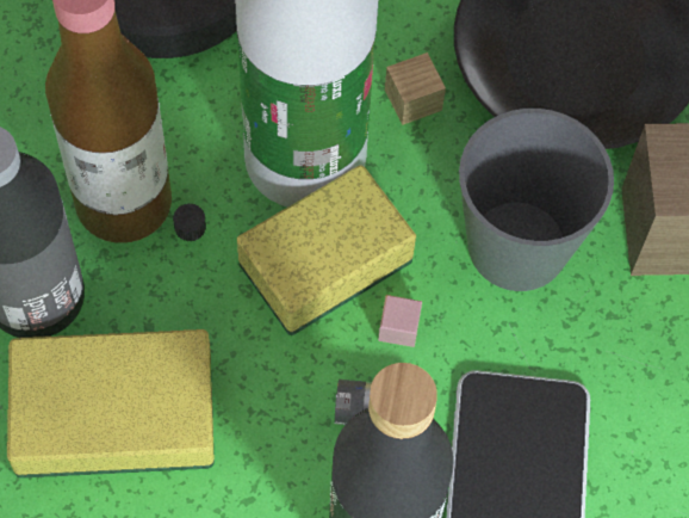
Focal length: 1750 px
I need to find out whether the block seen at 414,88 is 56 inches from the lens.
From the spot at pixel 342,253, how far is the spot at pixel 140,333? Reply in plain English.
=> Straight-line distance, the spot at pixel 342,253 to the spot at pixel 140,333: 5 inches.
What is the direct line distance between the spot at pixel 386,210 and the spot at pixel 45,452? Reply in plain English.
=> A string stretched from the spot at pixel 386,210 to the spot at pixel 45,452 would measure 9.6 inches.
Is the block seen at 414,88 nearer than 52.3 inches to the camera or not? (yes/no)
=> Yes
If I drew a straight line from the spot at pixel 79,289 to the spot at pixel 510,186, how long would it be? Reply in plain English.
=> Between the spot at pixel 79,289 and the spot at pixel 510,186, the distance is 10.5 inches.
